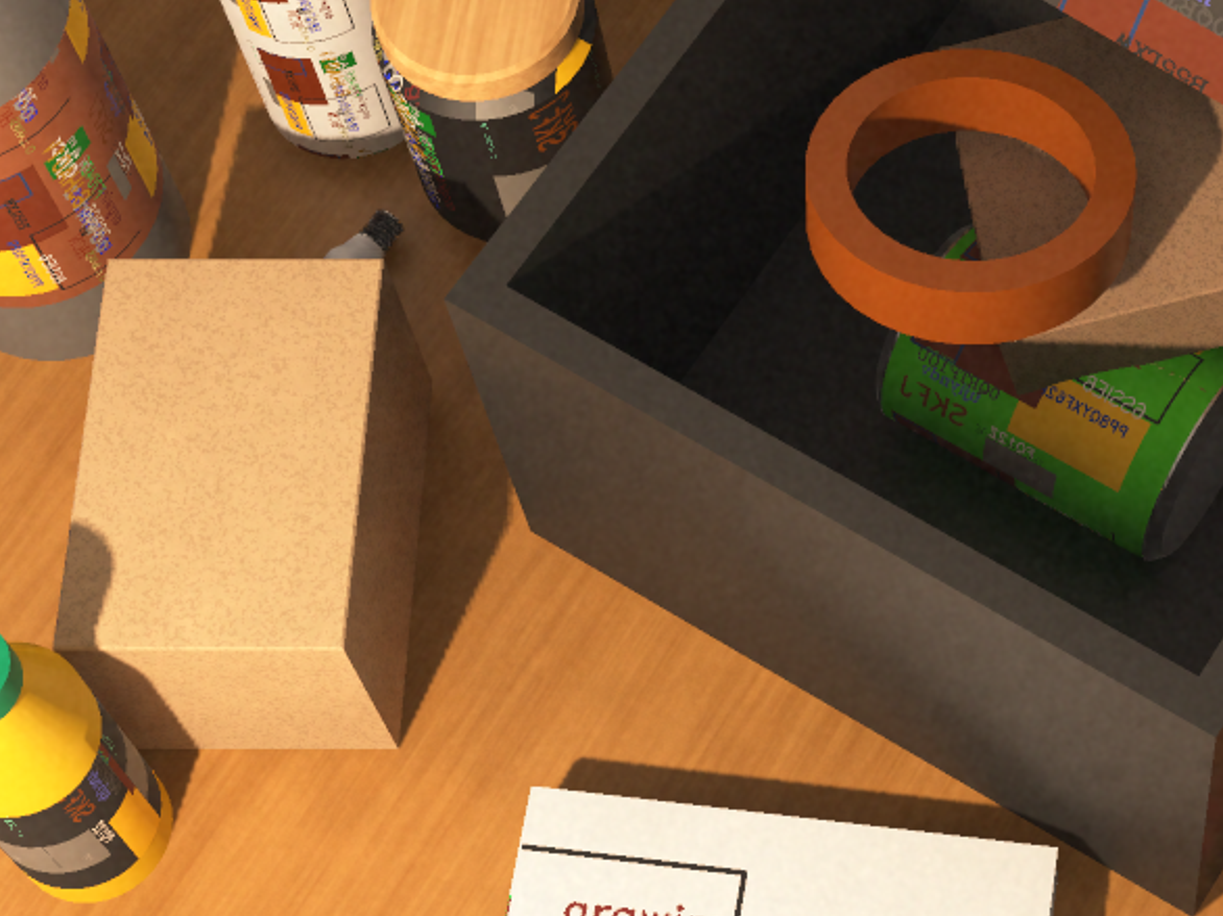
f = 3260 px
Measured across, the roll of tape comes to 9.9 centimeters.
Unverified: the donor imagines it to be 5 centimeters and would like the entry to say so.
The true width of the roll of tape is 9.9 centimeters.
